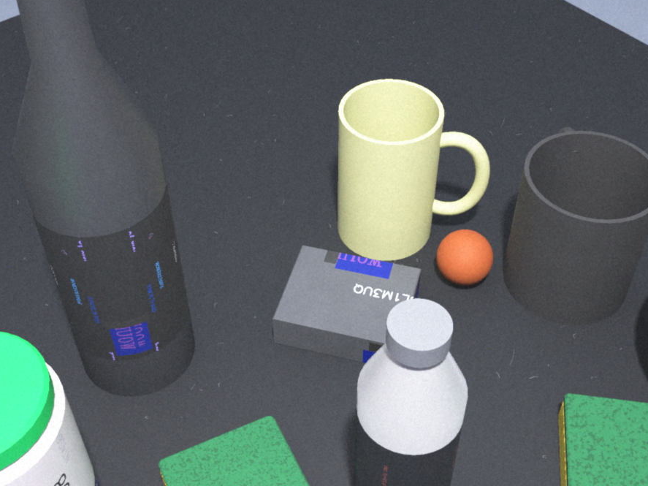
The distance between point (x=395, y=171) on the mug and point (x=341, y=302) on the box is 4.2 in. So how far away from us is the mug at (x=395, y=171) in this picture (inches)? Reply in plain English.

The range from the camera to the mug at (x=395, y=171) is 26.4 in.

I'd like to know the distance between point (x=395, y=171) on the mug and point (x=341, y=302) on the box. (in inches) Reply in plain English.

The straight-line distance between point (x=395, y=171) on the mug and point (x=341, y=302) on the box is 4.2 in.

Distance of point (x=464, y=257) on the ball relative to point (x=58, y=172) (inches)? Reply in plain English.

The 3D distance between point (x=464, y=257) on the ball and point (x=58, y=172) comes to 12.9 in.

